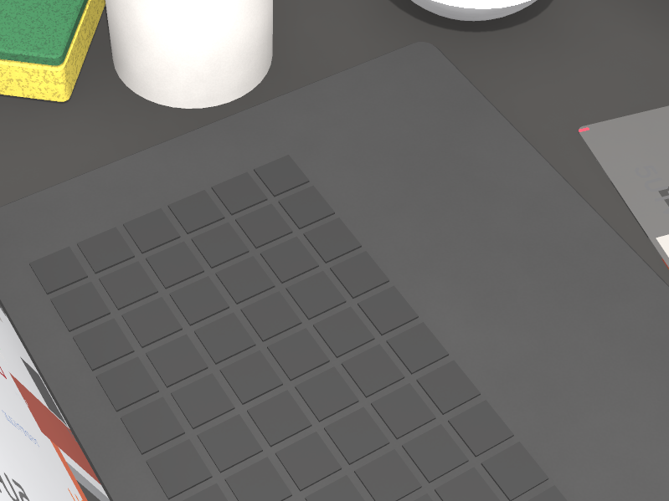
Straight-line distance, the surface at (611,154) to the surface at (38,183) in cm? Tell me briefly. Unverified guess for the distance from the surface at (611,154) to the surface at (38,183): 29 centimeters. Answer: 23.8 centimeters
